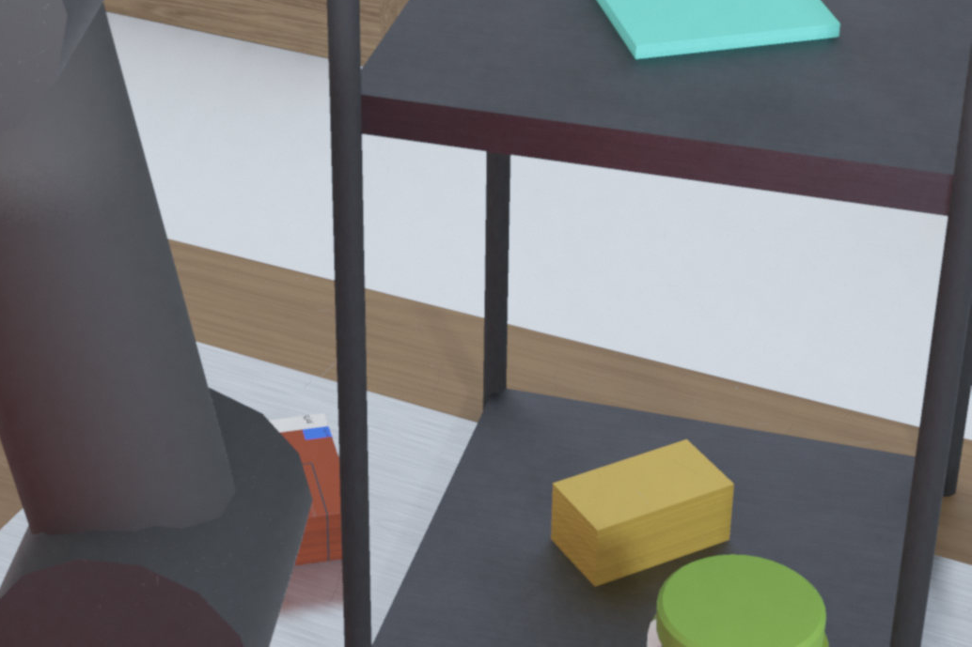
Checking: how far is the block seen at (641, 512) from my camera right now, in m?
Estimated at 1.148 m.
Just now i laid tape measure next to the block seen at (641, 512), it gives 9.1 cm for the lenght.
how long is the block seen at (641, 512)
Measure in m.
0.091 m end to end.
